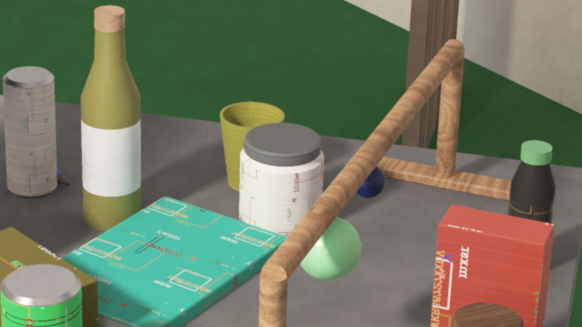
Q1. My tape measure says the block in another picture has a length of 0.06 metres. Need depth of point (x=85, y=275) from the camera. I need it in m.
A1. 1.5 metres

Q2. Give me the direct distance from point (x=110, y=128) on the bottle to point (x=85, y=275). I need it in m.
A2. 0.23 metres

